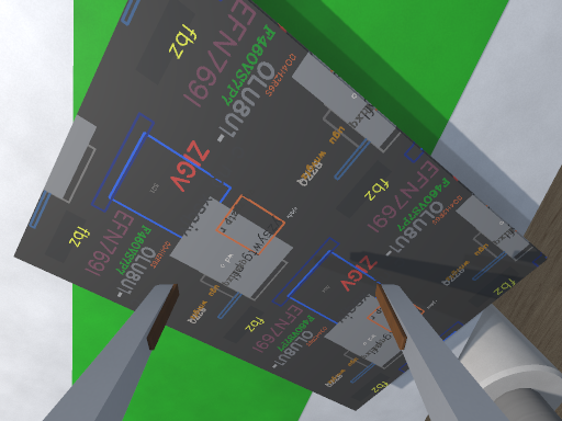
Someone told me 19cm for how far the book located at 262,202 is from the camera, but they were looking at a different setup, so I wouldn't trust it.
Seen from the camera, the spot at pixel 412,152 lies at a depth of 14cm.
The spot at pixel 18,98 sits 15cm from the camera.
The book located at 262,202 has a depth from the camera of 15cm.
